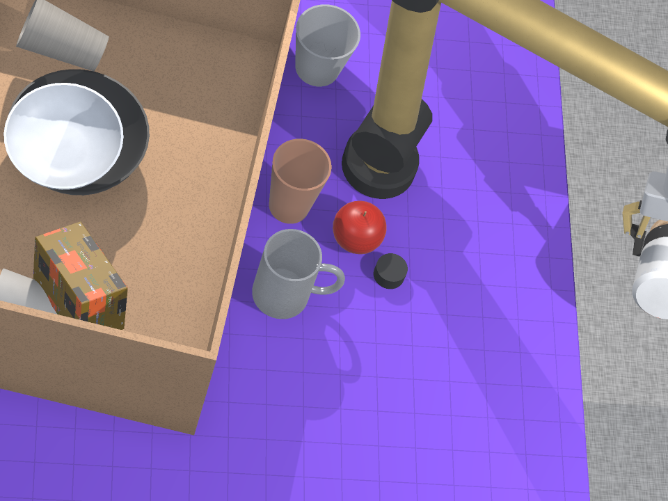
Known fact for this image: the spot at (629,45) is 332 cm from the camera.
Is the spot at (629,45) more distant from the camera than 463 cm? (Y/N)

N

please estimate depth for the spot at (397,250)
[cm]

230 cm

